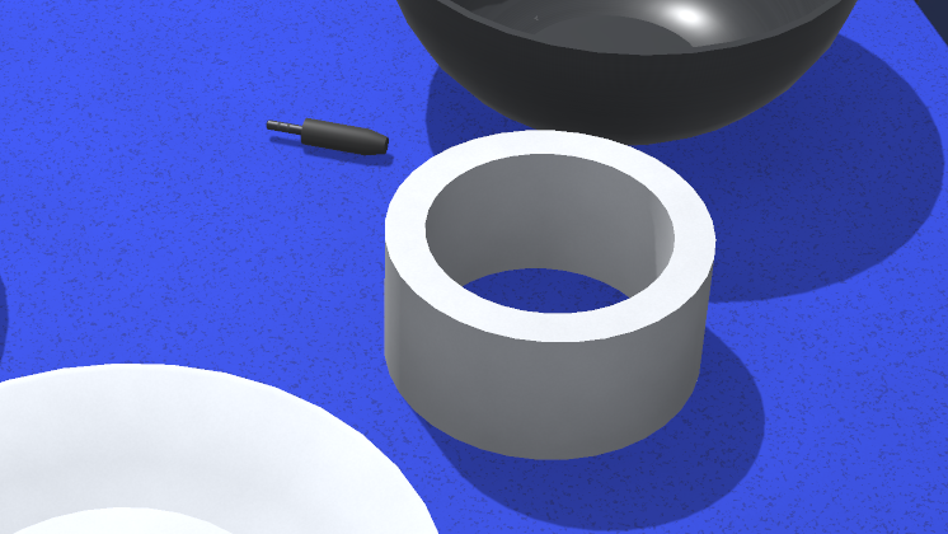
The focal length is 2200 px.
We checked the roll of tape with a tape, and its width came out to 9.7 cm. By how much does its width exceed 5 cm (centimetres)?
4.7 cm
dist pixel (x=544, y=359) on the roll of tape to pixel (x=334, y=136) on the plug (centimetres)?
16.6 cm
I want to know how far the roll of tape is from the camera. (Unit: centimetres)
63.6 cm
